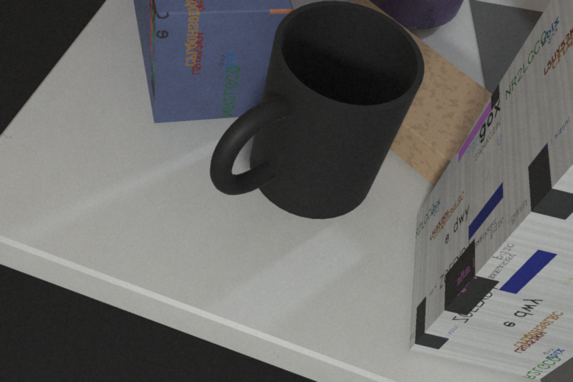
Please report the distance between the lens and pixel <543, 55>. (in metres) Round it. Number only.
0.23
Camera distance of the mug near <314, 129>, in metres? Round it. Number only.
0.28
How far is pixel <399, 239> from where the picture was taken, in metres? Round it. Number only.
0.34
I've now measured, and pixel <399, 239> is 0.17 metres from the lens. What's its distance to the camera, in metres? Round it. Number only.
0.17
